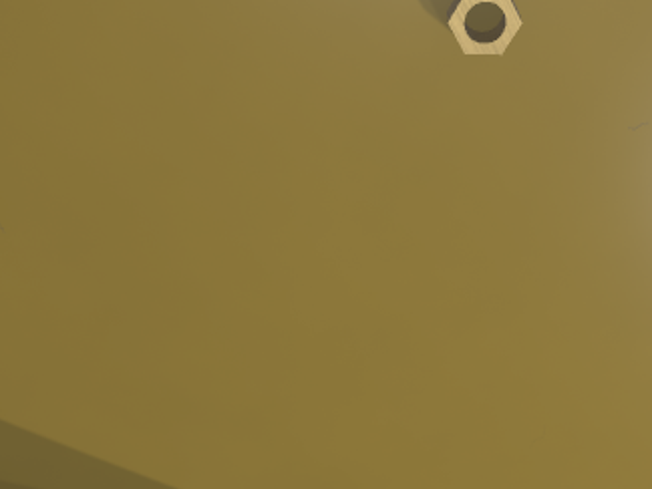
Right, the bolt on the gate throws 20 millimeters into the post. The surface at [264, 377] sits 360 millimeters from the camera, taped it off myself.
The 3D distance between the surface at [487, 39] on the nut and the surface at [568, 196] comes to 66 millimeters.
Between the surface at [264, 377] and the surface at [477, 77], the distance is 150 millimeters.
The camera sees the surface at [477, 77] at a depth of 284 millimeters.
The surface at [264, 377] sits 360 millimeters from the camera.
